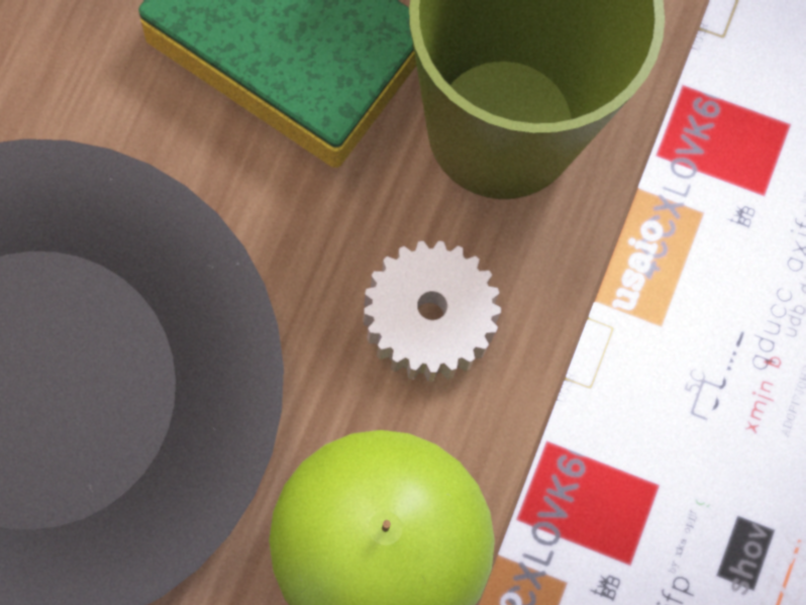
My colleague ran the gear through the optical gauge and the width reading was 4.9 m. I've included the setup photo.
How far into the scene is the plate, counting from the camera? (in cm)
57 centimetres
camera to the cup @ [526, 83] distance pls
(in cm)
59.3 centimetres
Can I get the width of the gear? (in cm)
Roughly 4.9 centimetres. The 4.9 m figure must have the wrong number or unit.
